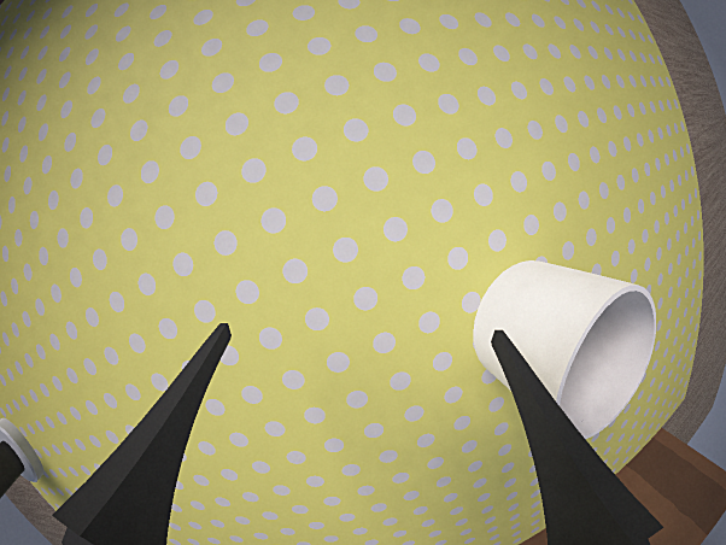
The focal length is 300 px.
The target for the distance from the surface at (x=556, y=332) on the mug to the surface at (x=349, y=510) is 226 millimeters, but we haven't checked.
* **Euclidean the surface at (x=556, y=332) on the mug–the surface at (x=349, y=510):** 228 millimeters
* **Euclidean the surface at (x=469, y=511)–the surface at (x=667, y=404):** 404 millimeters
